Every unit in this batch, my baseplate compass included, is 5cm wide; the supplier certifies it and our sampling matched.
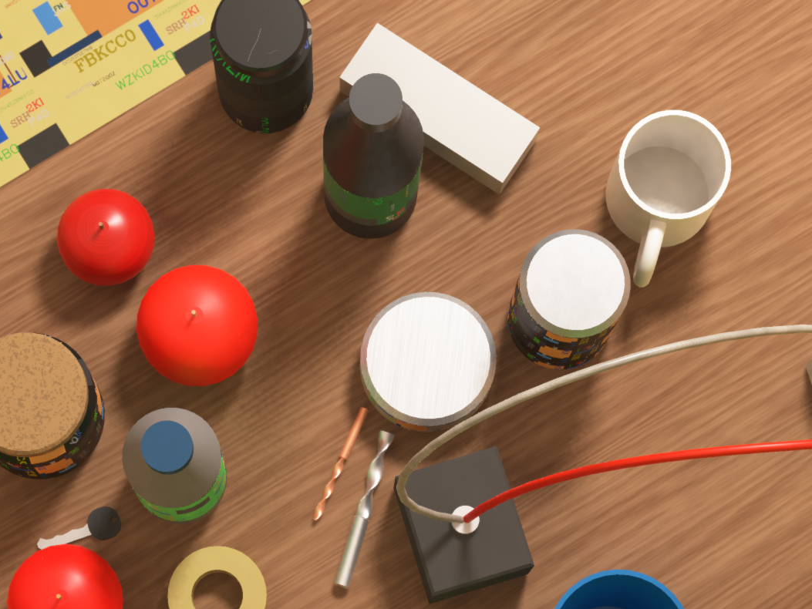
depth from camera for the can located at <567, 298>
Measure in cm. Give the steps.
Real span ≈ 6.4 cm
Endpoints: (516, 282), (619, 316)
Span in the image = sqrt((619 - 516)^2 + (316 - 282)^2) = 108 px
Focal length ≈ 2730 px
Depth = focal length * real span / span in the image = 2730 * 6.4 / 108 = 161.8 cm
